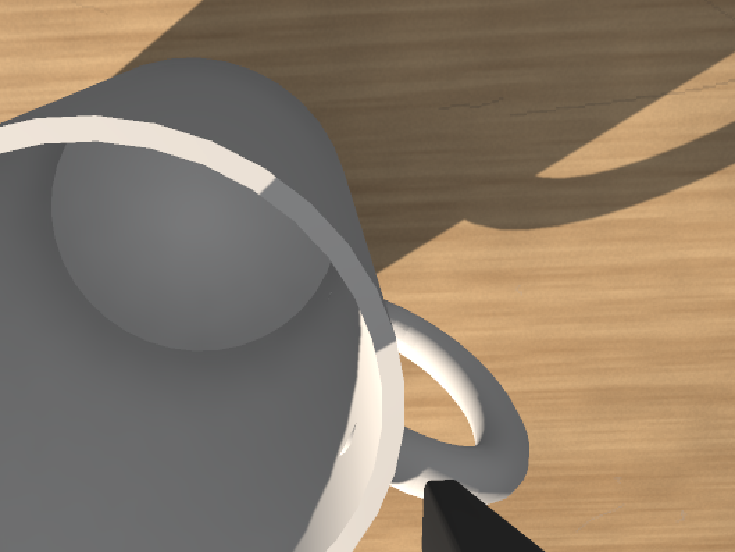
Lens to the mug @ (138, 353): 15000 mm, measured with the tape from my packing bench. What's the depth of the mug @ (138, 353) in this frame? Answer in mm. Roughly 197 mm. The 15000 mm figure must have the wrong number or unit.
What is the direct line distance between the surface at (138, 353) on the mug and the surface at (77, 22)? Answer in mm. 84 mm
